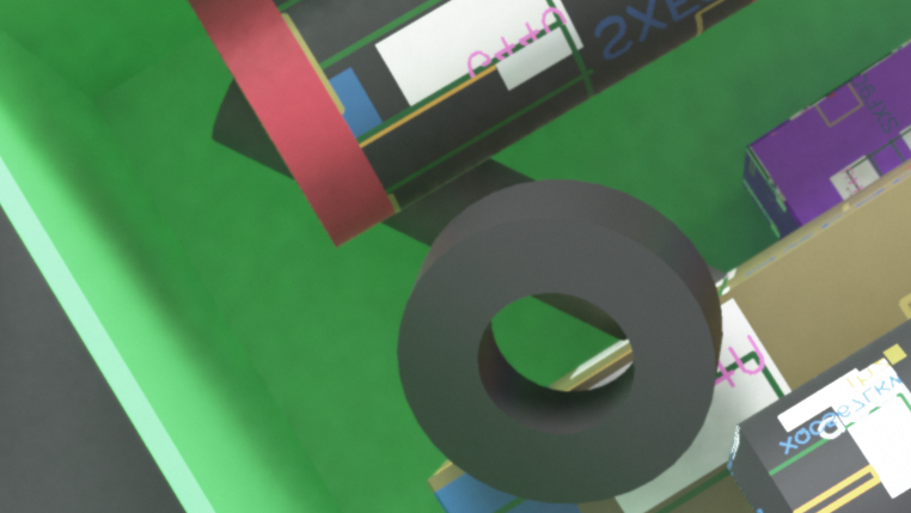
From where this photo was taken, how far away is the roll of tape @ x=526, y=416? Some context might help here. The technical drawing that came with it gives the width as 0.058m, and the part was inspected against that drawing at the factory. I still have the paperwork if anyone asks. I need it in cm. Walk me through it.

Physical span ≈ 5.8 cm (given)
Edge pixels: (410, 293), (712, 389)
Span in pixels = √((712 − 410)² + (389 − 293)²) = 317 px
Focal length ≈ 2970 px
Distance from the camera = focal length × physical span / span in pixels = 2970 × 5.8 / 317 = 54.3 cm
